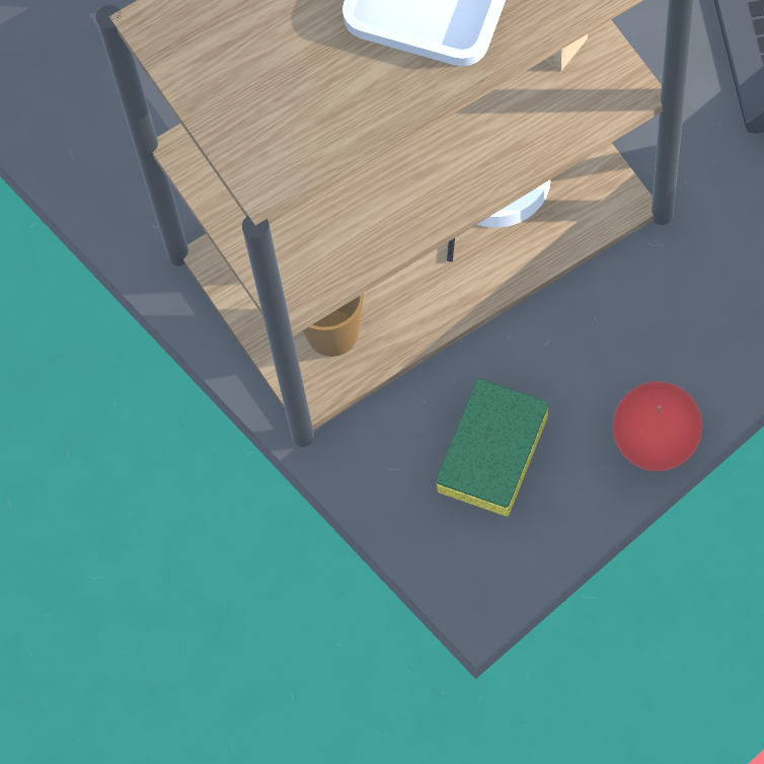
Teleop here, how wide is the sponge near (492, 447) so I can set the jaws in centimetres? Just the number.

7

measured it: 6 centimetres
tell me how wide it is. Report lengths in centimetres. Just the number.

6

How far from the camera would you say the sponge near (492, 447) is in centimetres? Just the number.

213

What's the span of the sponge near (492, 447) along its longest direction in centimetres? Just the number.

9

